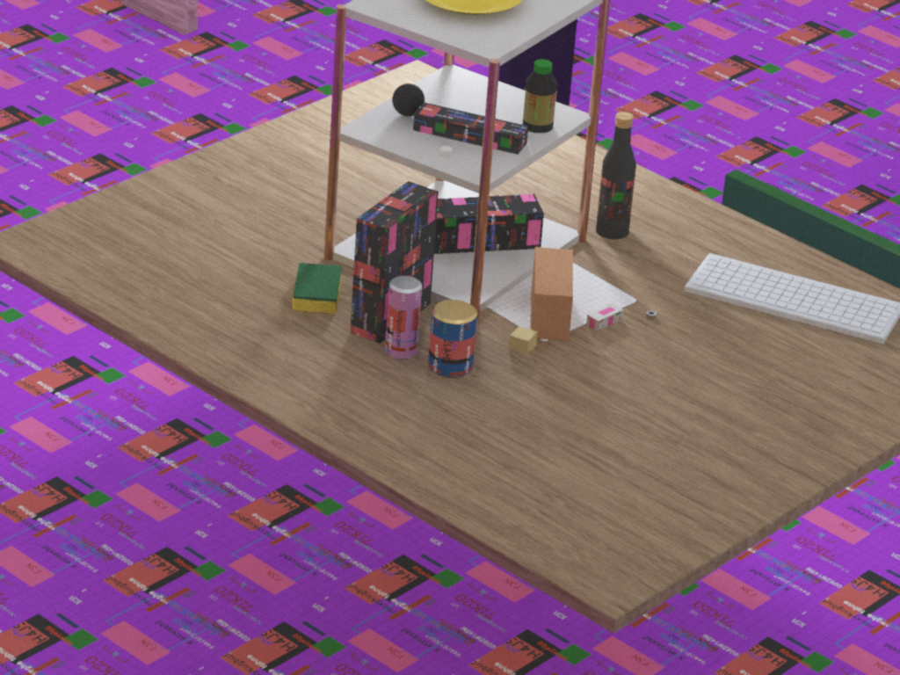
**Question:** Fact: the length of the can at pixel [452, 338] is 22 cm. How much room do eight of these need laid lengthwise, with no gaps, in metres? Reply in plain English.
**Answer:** That comes to 1.76m.

